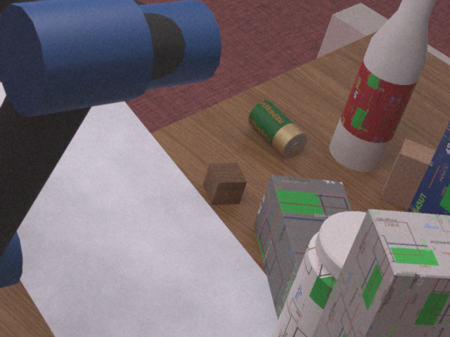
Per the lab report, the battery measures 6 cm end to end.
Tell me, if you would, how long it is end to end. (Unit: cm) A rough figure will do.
6 cm

